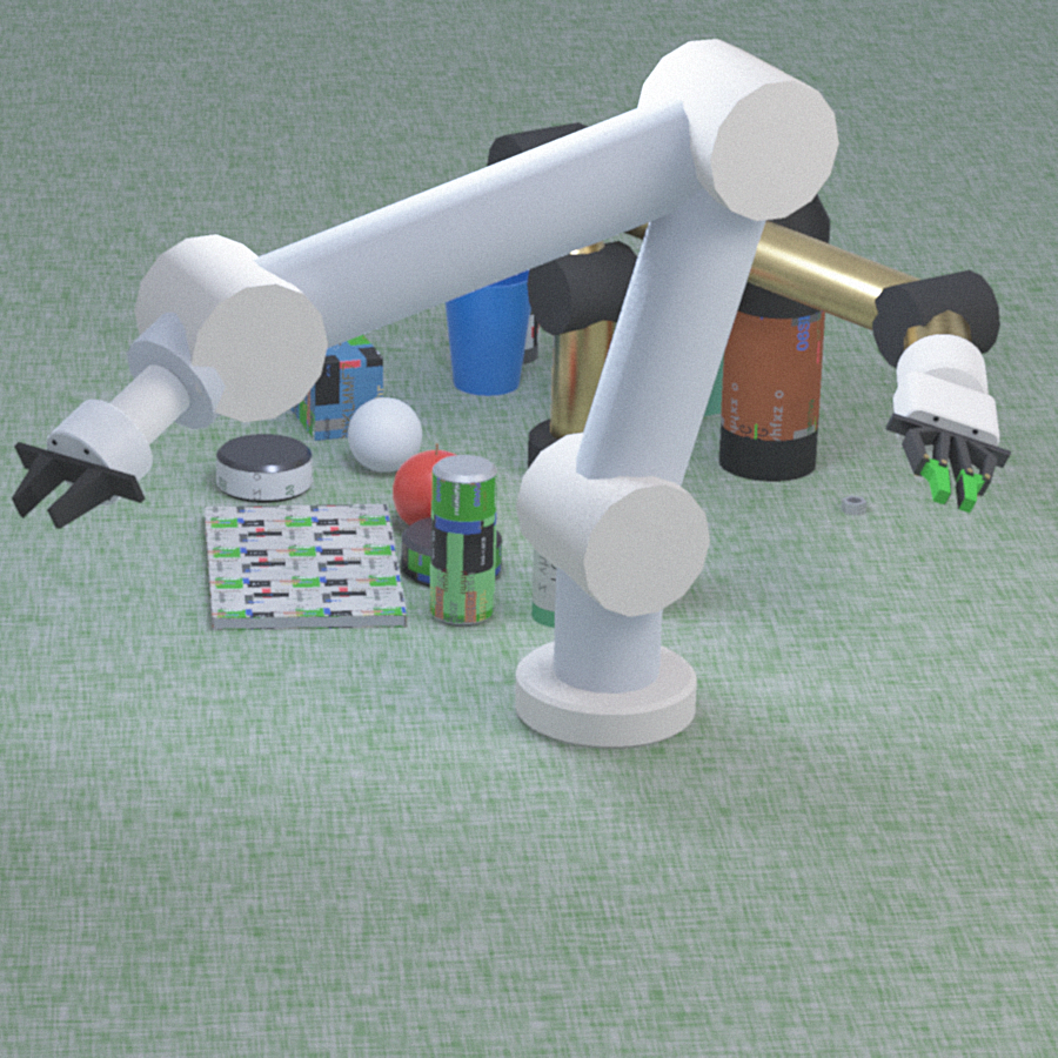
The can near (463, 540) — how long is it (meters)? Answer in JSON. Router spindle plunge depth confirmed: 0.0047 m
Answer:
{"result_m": 0.14}
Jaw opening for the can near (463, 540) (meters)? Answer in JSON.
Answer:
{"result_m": 0.05}
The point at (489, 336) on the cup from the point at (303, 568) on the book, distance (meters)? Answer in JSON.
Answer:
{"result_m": 0.46}
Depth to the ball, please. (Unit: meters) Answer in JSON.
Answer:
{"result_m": 3.52}
